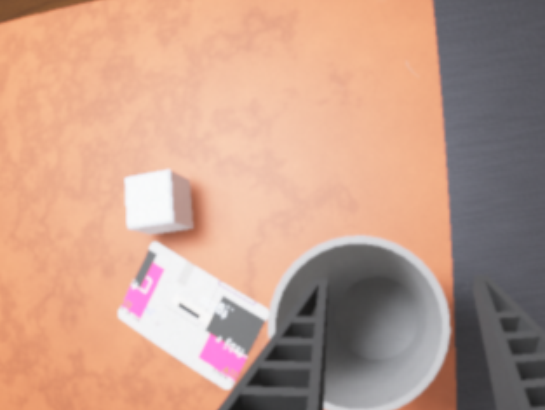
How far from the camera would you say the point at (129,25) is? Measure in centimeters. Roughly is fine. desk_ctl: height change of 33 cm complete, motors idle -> roughly 37 cm
